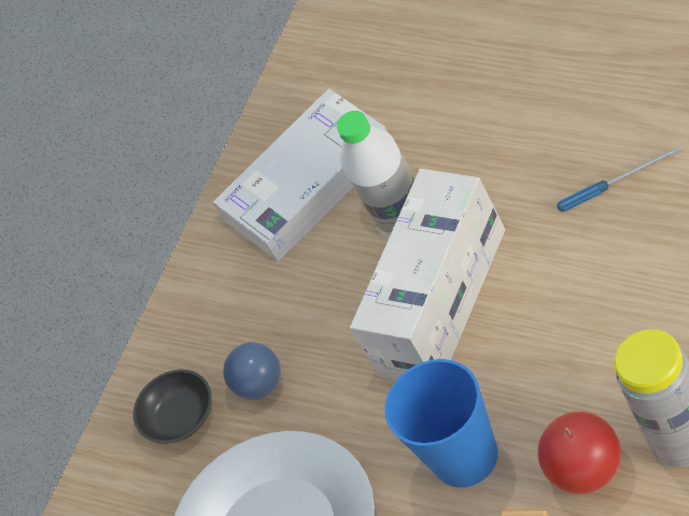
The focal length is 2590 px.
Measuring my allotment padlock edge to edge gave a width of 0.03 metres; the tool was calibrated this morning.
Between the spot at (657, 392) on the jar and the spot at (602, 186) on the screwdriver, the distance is 0.35 metres.
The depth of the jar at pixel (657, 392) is 2.24 metres.
